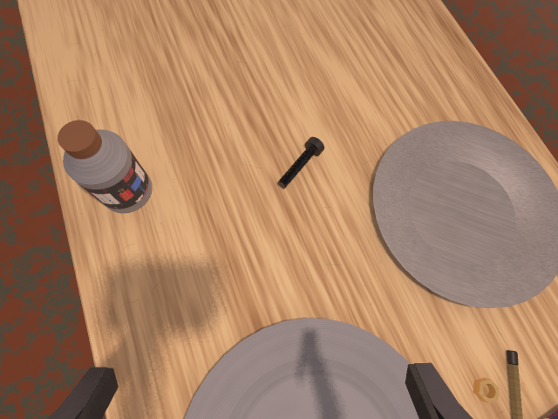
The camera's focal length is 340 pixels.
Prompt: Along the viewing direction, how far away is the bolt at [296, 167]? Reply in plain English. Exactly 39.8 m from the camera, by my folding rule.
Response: It looks closer to 39.8cm, so I'd double-check that 39.8 m.

